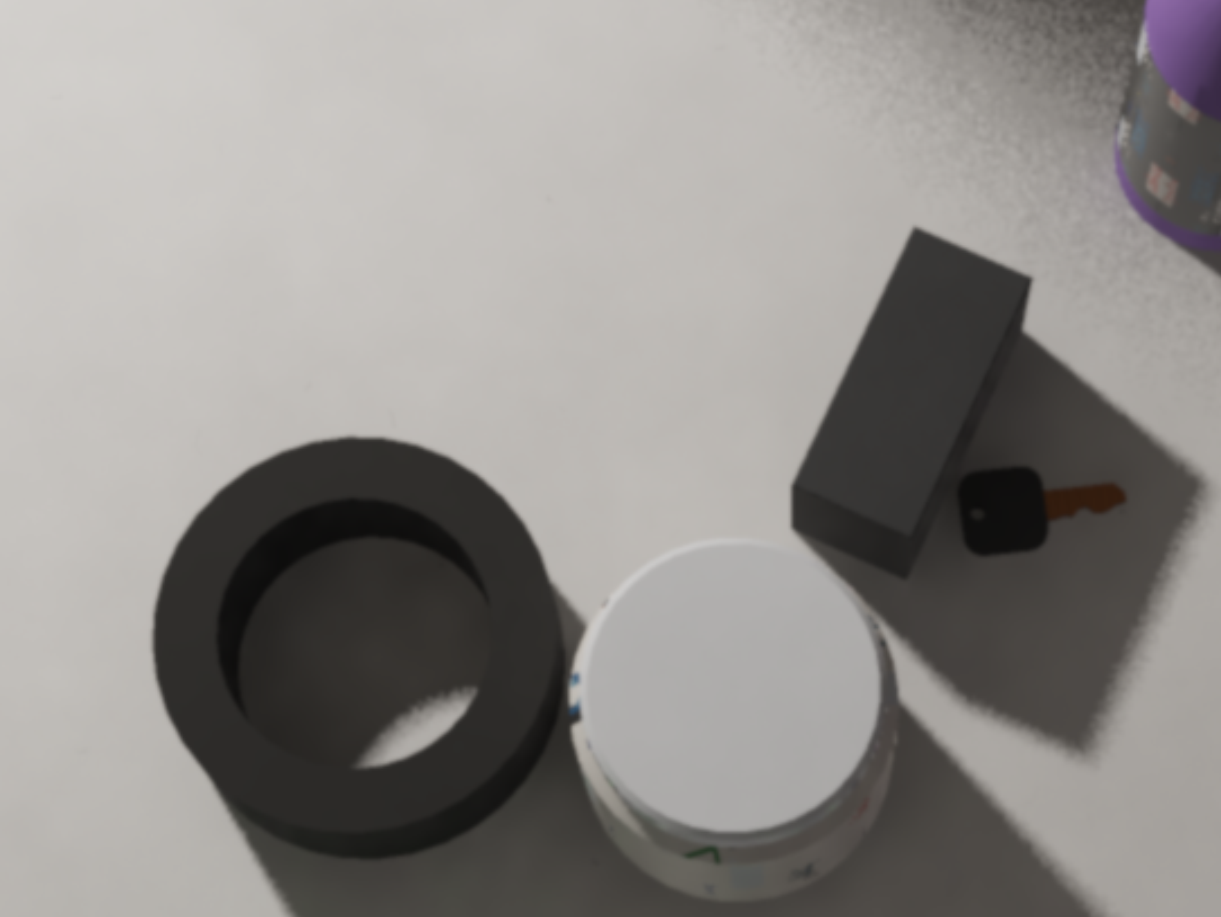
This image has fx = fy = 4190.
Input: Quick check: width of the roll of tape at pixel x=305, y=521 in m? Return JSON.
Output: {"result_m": 0.11}
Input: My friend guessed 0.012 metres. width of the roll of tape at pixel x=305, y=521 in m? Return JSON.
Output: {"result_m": 0.11}
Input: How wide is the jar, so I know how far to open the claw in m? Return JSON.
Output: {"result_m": 0.087}
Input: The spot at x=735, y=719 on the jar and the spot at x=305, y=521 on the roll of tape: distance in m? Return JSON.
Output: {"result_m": 0.152}
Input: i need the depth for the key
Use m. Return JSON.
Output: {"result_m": 1.21}
